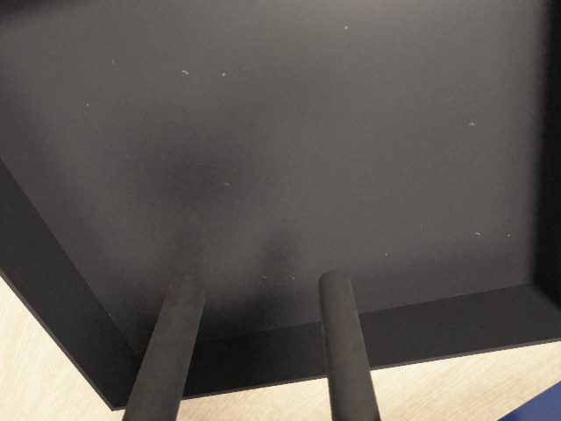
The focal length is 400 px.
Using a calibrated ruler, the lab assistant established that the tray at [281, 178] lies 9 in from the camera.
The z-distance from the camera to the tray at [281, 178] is 9 in.
